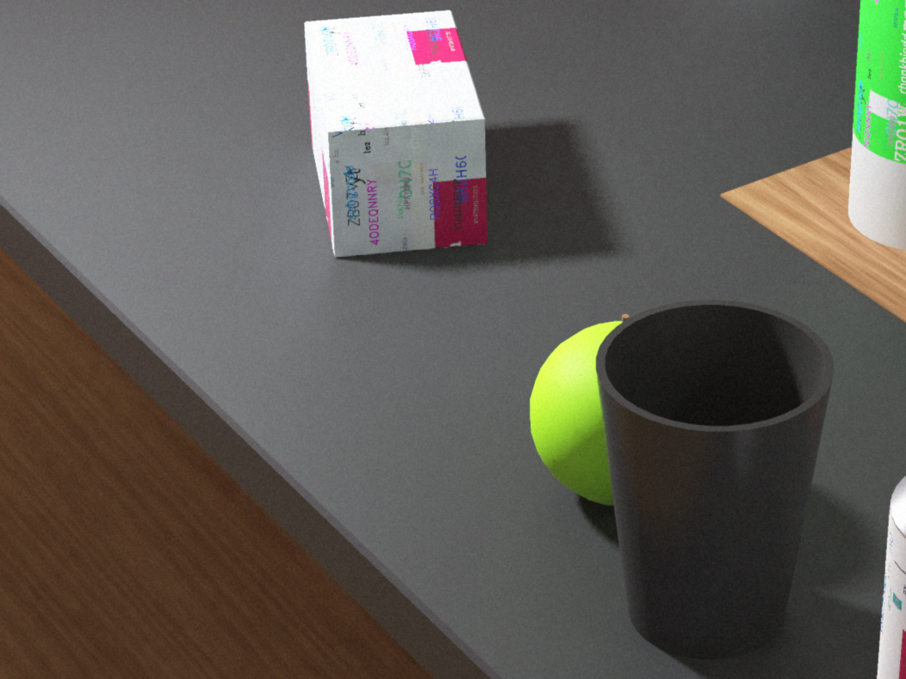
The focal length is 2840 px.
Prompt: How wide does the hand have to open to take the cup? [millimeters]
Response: 67

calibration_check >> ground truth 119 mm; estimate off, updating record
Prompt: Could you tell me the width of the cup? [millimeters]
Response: 119

